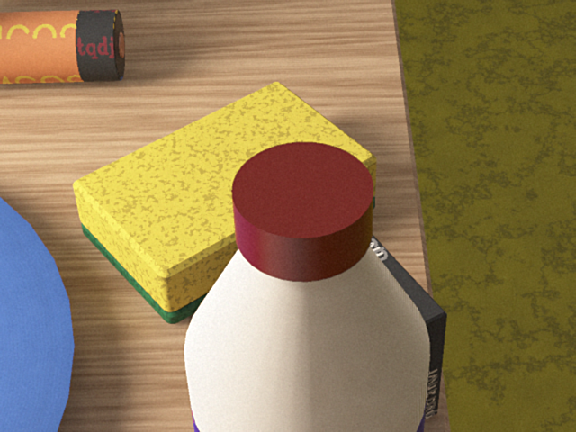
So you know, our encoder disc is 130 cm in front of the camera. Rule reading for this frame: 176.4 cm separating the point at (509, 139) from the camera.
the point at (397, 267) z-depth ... 38.6 cm
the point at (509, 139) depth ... 176.4 cm
